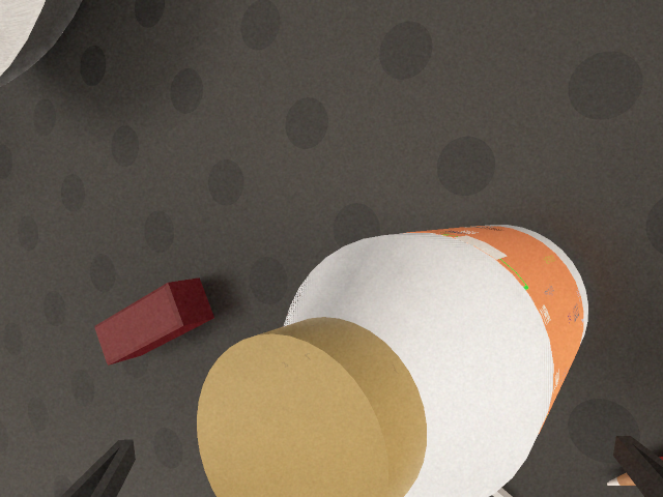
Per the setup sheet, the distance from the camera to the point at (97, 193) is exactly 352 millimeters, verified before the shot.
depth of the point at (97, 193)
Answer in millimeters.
352 millimeters
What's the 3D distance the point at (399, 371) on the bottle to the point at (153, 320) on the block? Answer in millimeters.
226 millimeters
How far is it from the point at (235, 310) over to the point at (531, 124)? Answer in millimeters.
177 millimeters
